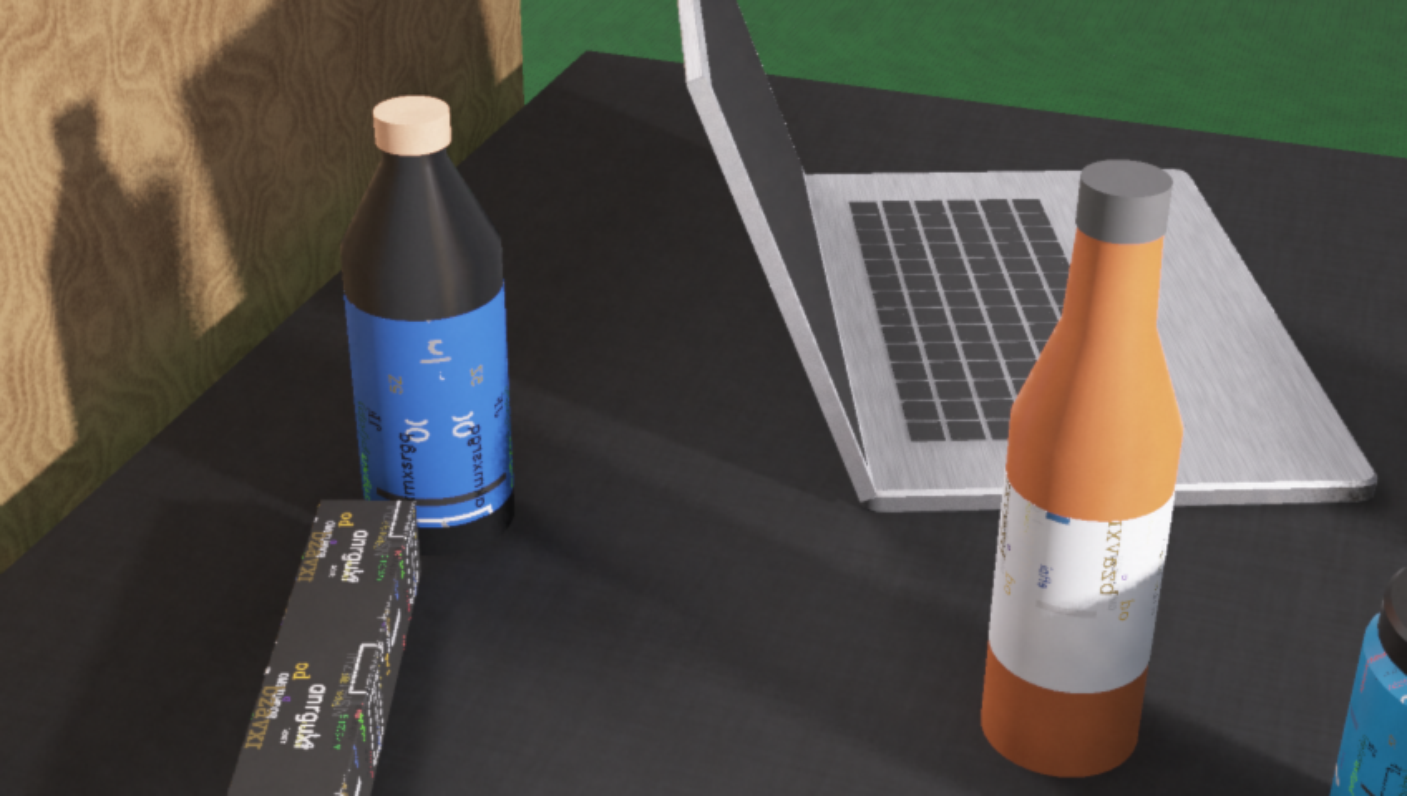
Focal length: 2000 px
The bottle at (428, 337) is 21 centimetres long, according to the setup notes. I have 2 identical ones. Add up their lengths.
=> 42 centimetres.
